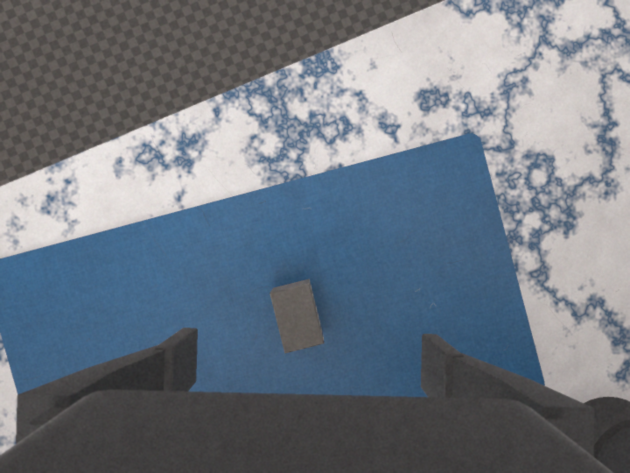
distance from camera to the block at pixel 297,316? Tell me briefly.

Close to 0.201 m.

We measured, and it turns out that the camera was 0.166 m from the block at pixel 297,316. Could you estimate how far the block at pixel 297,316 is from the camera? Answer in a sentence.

The camera is 0.166 m from the block at pixel 297,316.

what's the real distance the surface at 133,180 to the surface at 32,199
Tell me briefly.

Straight line: 0.068 m.

